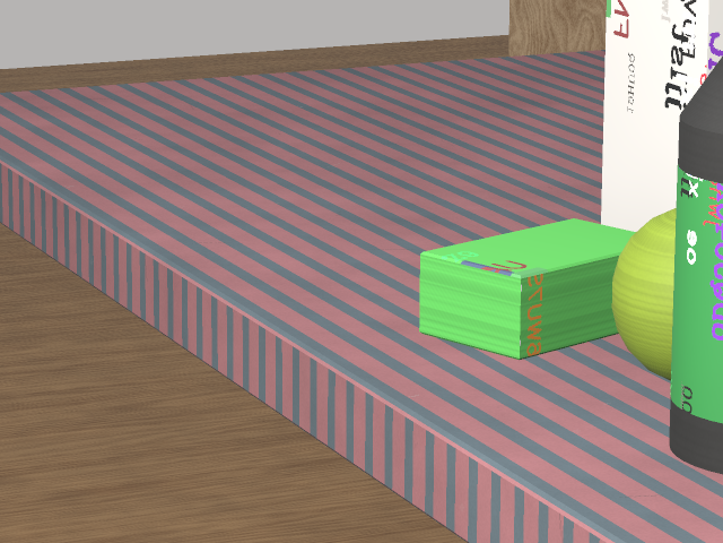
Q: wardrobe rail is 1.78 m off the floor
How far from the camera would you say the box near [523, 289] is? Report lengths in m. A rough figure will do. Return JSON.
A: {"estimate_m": 0.96}
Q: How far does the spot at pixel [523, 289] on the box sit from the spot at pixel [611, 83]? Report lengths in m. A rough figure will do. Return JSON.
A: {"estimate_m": 0.13}
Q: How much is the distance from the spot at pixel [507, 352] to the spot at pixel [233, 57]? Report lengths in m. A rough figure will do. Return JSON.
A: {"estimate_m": 4.59}
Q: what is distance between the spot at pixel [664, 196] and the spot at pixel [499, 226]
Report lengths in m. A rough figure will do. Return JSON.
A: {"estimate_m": 0.13}
